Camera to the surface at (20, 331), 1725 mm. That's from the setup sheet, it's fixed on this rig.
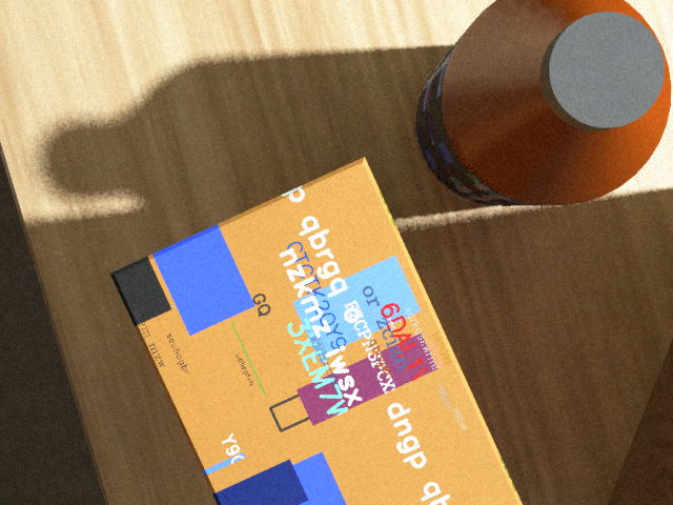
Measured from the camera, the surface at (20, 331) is 1725 mm away.
